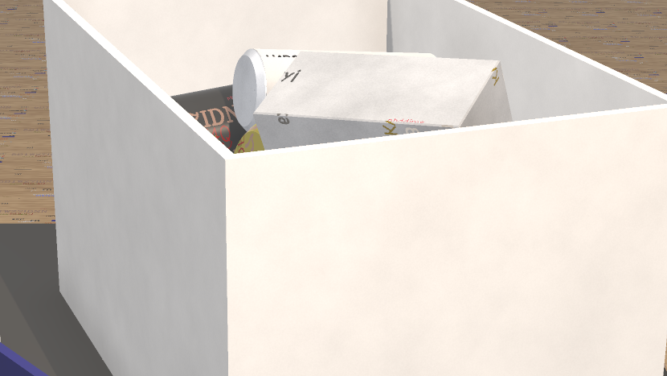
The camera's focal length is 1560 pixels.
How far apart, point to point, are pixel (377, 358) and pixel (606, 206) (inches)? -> 5.8 inches.
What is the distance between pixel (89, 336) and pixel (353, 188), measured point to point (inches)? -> 14.1 inches.
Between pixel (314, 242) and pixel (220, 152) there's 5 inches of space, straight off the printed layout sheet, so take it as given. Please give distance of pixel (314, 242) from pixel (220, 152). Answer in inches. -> 5 inches.
